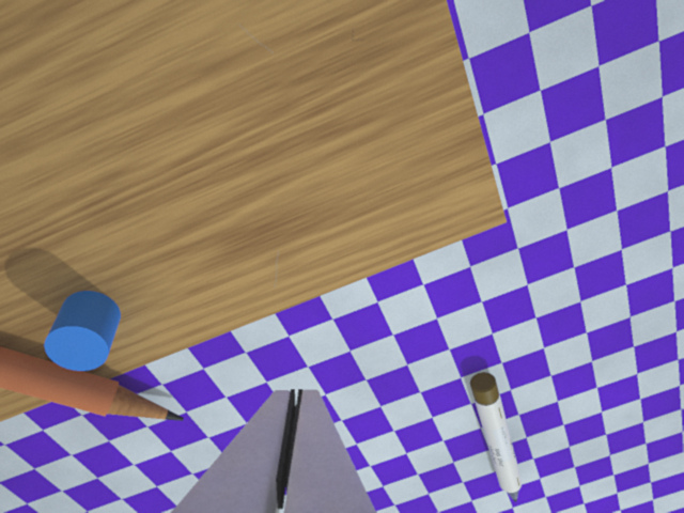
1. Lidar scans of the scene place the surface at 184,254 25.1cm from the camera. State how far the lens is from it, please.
25.1cm.
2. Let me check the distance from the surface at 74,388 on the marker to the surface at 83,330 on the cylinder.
About 4.8cm.
